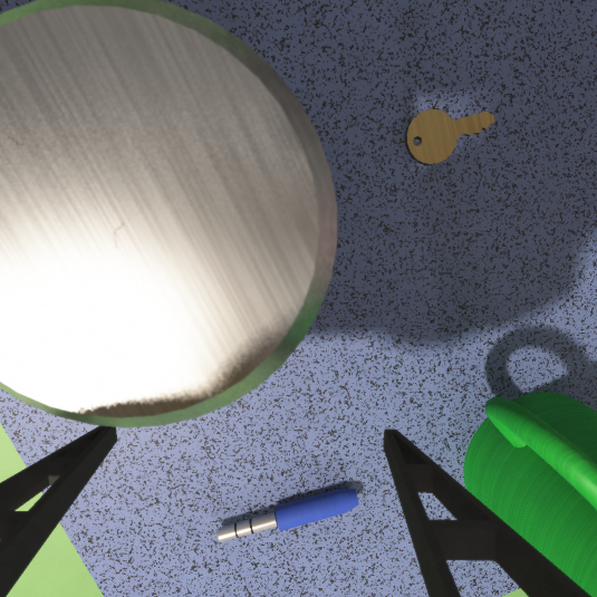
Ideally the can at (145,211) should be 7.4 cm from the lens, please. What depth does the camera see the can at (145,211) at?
6.4 cm
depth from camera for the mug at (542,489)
15.5 cm
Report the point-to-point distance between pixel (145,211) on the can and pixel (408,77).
15.2 cm
